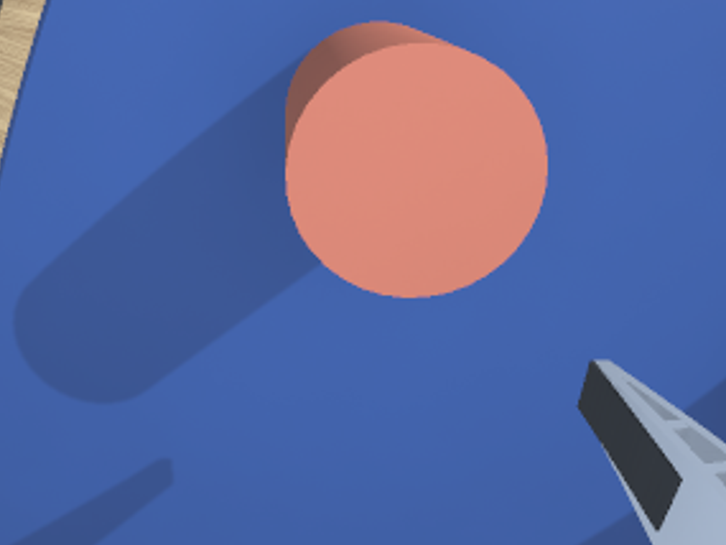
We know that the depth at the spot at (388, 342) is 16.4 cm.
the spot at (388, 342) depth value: 16.4 cm
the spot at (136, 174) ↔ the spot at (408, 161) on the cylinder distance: 7.1 cm
